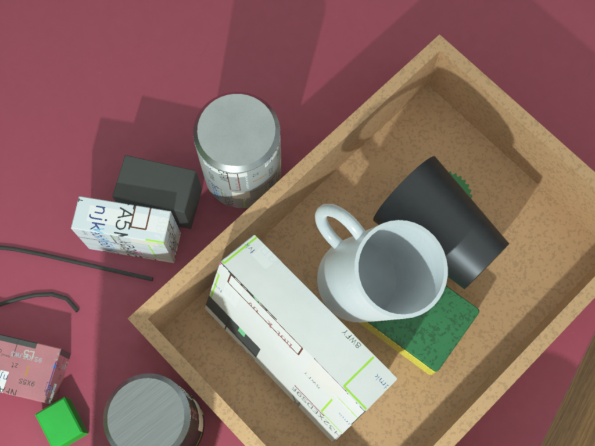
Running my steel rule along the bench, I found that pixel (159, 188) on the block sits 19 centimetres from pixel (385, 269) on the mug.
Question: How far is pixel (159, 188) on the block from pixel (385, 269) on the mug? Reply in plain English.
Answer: Measured in 3D, the distance from pixel (159, 188) on the block to pixel (385, 269) on the mug is 19 centimetres.

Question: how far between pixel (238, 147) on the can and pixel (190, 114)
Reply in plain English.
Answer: Straight-line distance, pixel (238, 147) on the can to pixel (190, 114): 13 centimetres.

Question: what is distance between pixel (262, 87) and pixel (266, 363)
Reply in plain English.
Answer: The vector from pixel (262, 87) to pixel (266, 363) has a length of 25 centimetres.

